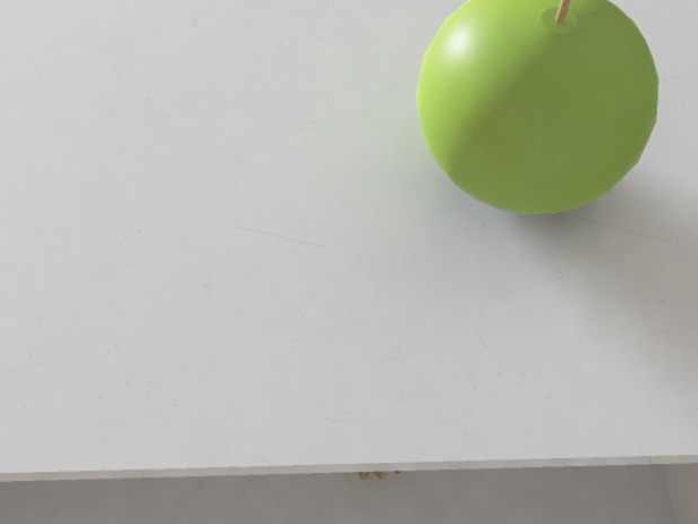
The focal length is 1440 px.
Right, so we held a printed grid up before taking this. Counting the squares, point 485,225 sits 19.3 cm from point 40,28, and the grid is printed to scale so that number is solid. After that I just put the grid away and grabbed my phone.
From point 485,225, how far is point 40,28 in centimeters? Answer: 19.3
